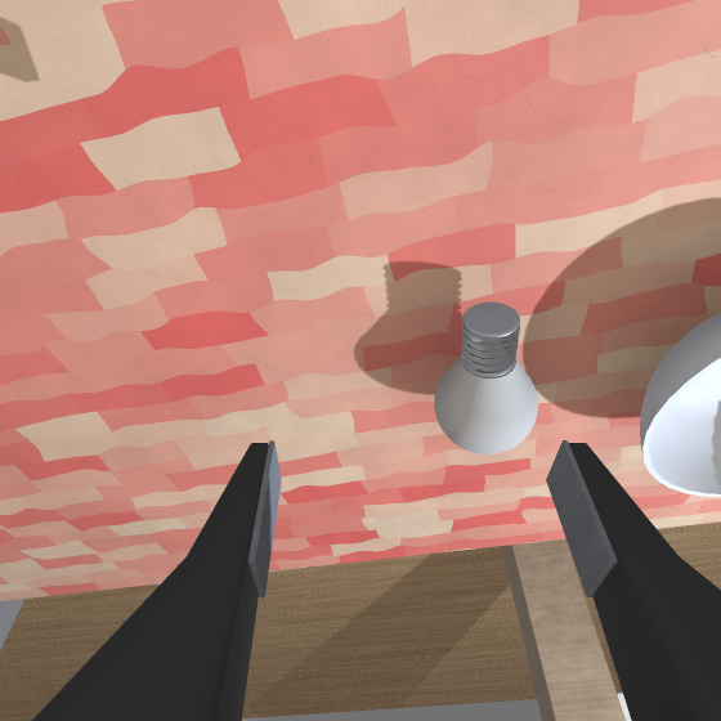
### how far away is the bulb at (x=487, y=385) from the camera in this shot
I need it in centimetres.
22.9 cm

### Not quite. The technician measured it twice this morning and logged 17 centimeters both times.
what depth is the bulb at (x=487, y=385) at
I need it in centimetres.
17 cm

